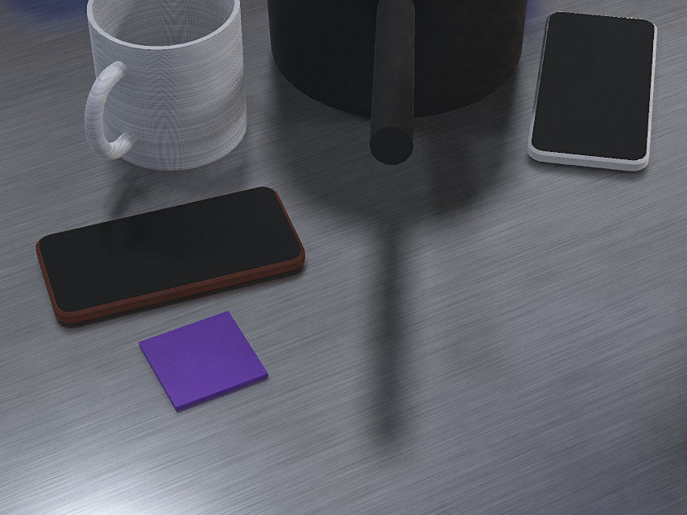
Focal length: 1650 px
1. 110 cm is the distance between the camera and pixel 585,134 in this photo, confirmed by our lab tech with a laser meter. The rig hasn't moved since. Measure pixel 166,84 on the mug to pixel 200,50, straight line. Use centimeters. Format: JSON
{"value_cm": 3.1}
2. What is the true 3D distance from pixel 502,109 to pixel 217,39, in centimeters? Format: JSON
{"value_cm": 21.5}
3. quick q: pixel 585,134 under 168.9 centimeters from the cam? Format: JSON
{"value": true}
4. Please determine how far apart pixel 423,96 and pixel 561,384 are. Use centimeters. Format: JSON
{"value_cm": 25.9}
